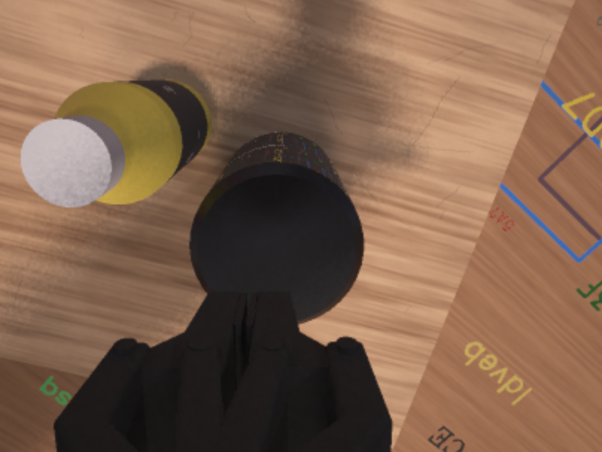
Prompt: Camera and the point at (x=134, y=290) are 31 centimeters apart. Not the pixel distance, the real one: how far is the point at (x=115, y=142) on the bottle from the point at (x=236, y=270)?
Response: It comes to 7 centimeters.

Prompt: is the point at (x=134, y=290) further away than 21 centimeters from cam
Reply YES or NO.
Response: YES.

